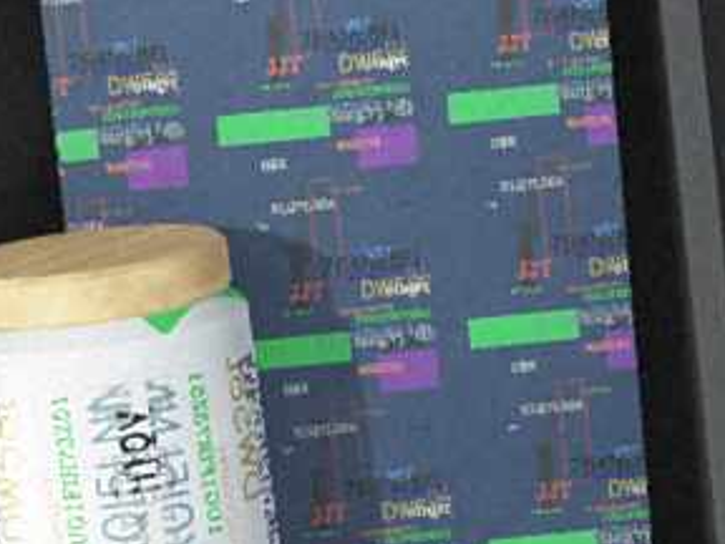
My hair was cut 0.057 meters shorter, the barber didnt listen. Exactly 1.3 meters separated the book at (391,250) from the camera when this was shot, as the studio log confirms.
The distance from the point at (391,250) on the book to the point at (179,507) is 0.12 meters.
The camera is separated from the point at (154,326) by 1.22 meters.
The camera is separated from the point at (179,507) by 1.23 meters.
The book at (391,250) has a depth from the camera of 1.3 meters.
